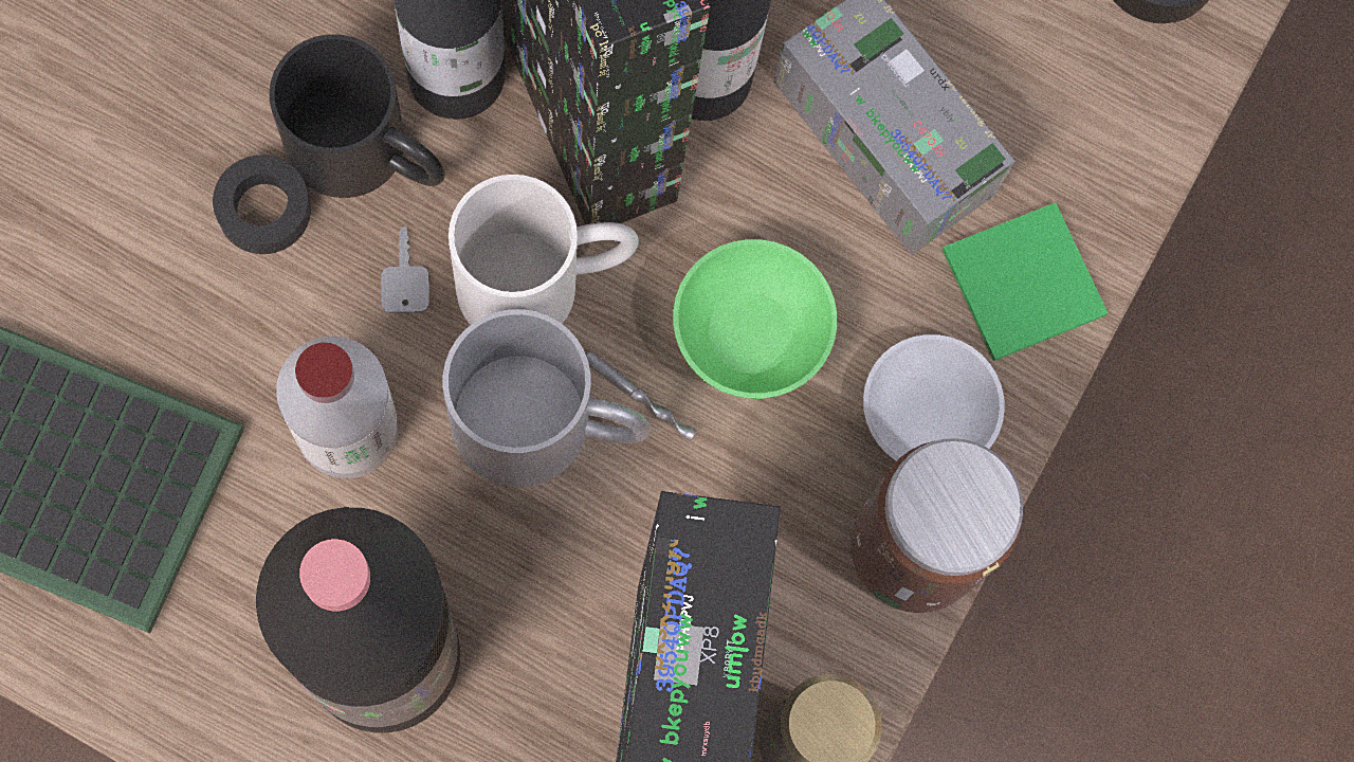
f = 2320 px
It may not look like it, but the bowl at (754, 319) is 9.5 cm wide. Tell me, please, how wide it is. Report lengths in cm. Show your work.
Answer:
Real size = 9.5 cm (your figure)
No estimate is needed, so the answer is 9.5 cm.
